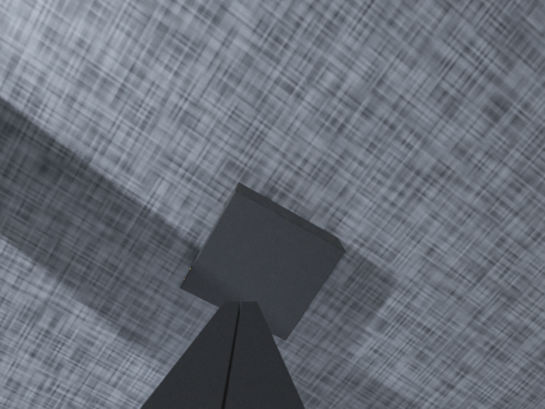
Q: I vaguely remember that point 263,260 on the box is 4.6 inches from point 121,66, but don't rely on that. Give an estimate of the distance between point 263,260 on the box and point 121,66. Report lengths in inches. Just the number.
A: 6.2
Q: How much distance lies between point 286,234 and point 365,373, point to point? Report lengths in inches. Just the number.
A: 6
